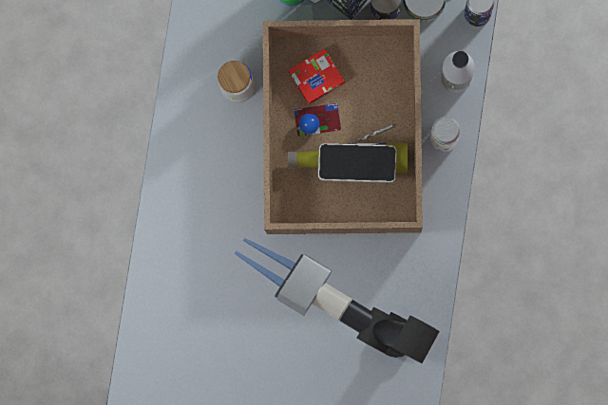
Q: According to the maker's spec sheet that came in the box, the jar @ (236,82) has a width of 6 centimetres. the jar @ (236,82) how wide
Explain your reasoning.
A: True size = 6.0 cm (from the question)
So the width is 6.0 cm.
